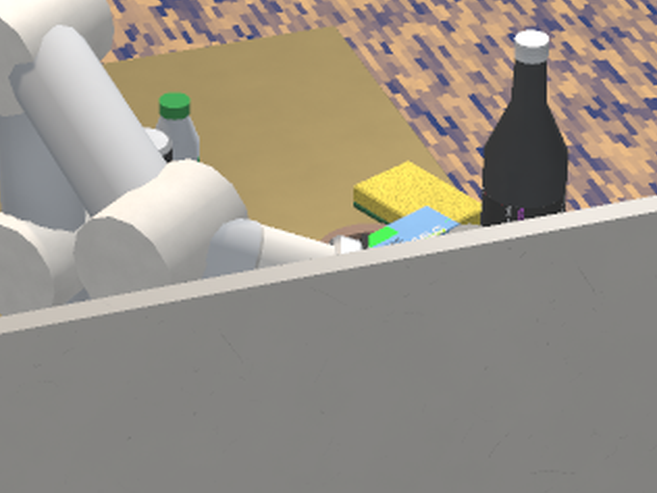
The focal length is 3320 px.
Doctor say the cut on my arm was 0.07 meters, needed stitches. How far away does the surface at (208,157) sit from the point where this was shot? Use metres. 3.31
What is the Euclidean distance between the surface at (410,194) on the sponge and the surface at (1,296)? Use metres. 0.49
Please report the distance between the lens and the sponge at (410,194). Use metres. 3.2
